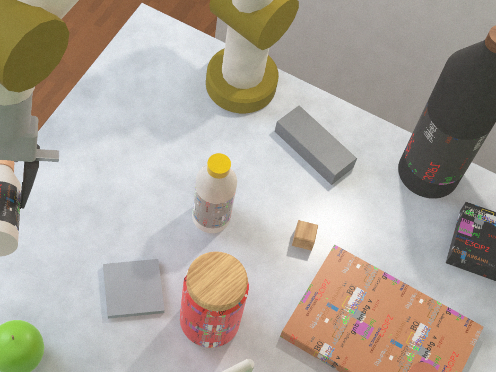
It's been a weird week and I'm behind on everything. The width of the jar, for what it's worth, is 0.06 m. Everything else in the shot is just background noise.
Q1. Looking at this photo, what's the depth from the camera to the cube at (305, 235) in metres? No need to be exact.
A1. 1

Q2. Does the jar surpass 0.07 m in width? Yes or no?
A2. no

